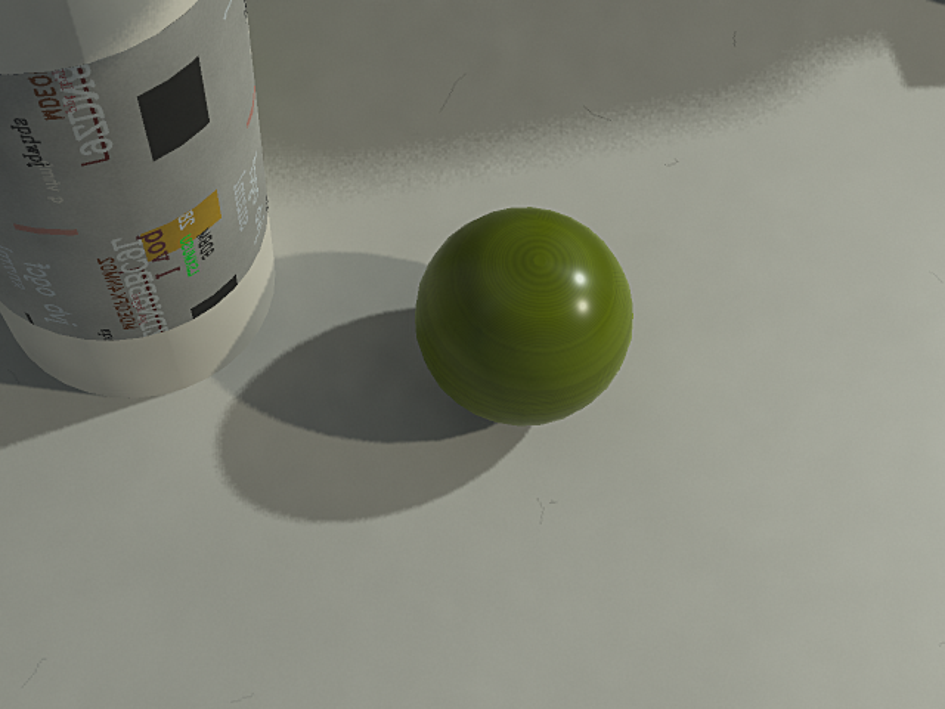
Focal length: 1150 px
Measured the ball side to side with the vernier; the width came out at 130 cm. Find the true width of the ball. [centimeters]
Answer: Roughly 6.4 cm. The 130 cm figure must have the wrong number or unit.
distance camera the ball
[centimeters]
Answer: 32 cm
